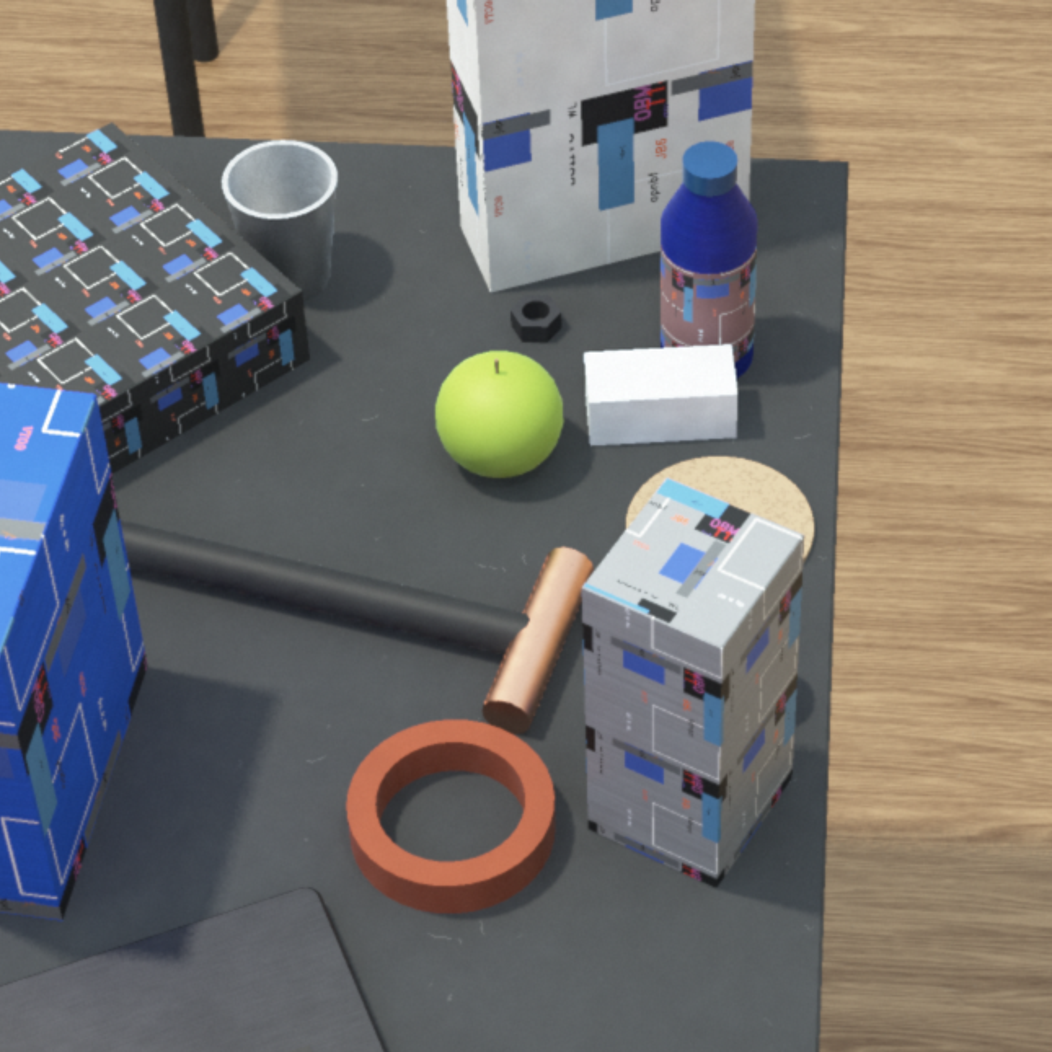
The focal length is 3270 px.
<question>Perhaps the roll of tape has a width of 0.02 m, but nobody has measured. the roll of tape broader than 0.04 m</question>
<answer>Yes.</answer>
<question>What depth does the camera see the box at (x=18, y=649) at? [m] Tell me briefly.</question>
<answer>The box at (x=18, y=649) is at a depth of 1.51 m.</answer>
